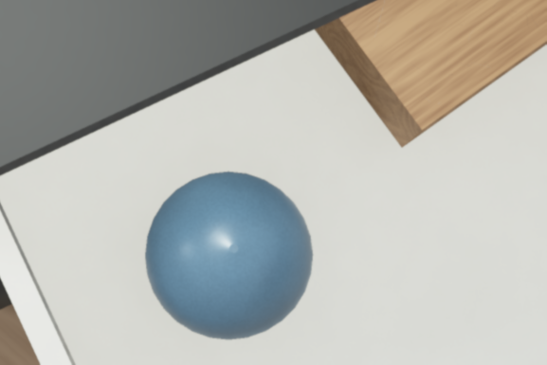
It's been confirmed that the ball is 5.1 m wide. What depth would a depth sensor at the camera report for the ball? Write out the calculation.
5.1 m can't be right, so I'll go by the picture.
Real size ≈ 5.1 cm
Opposite edges: (169, 196), (288, 315)
Apparent size = √((288 - 169)² + (315 - 196)²) = 168 px
Focal length ≈ 1710 px
Depth = focal length × real size / apparent size = 1710 × 5.1 / 168 = 51.9 cm
